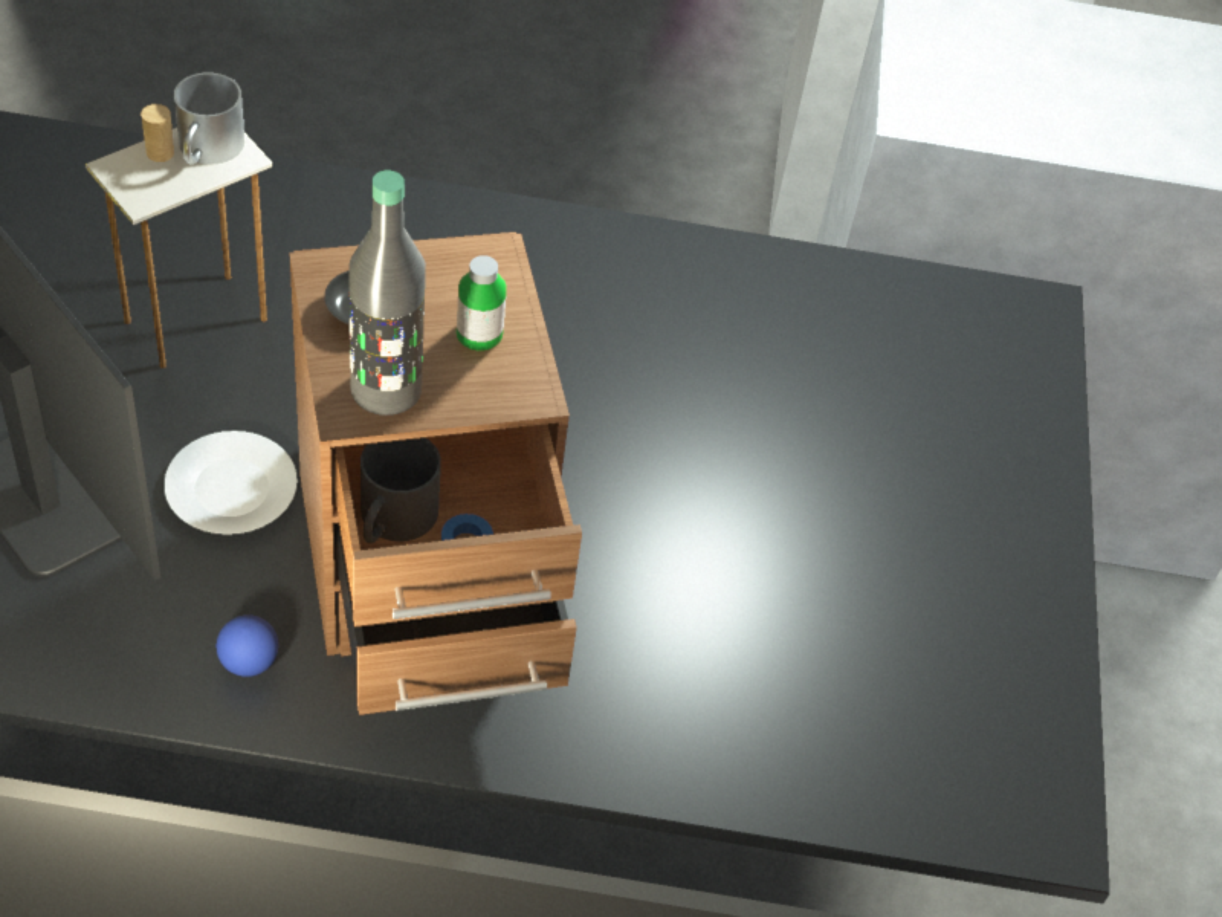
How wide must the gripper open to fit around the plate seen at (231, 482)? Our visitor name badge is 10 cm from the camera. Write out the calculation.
Depth: about 240.3 cm
Endpoints: (165, 482), (295, 482)
Apparent size = 295 - 165 = 130 px
Focal length: about 1870 px
Physical size = depth * apparent size / focal length = 240.3 * 130 / 1870 = 16.7 cm
